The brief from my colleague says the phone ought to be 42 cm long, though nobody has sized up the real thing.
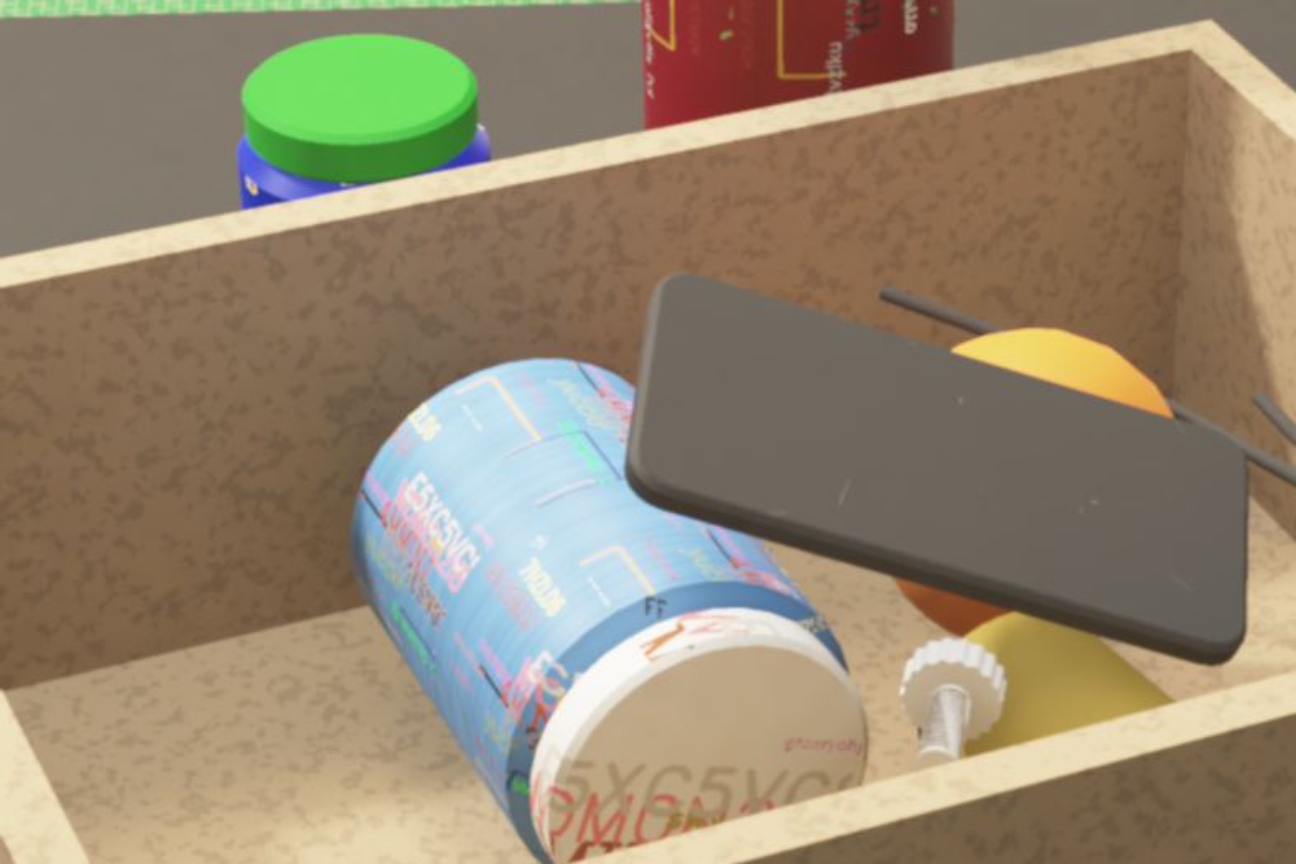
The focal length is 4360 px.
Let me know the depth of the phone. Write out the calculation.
True size: about 15.1 cm
Edge pixels: (637, 380), (1247, 556)
Apparent size = sqrt((1247 - 637)^2 + (556 - 380)^2) = 635 px
Distance = focal length * true size / apparent size = 4360 * 15.1 / 635 = 103.7 cm
